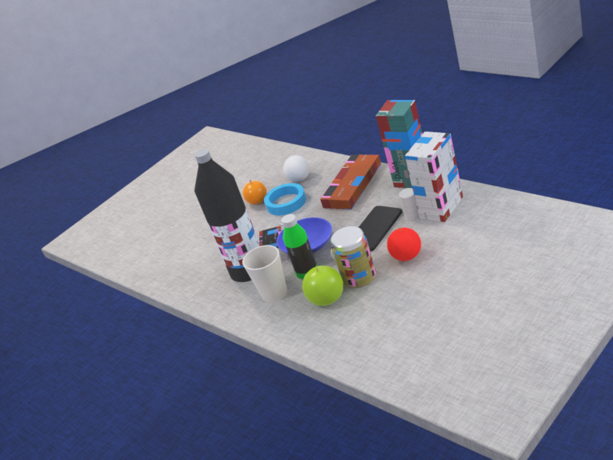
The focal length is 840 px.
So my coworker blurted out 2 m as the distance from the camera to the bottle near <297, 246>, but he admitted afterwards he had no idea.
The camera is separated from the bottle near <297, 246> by 1.74 m.
